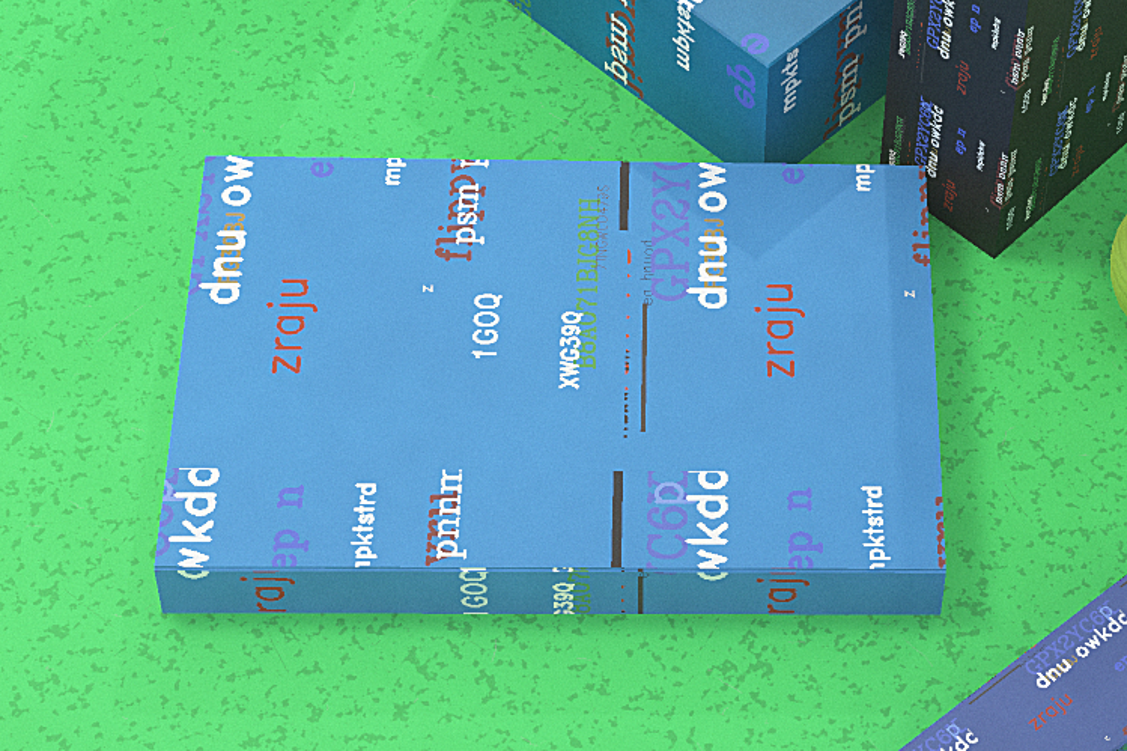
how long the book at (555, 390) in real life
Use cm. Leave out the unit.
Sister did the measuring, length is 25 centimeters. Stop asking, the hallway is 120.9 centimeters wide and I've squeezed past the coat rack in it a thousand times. 25
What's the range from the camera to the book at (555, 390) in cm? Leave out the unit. 113.1
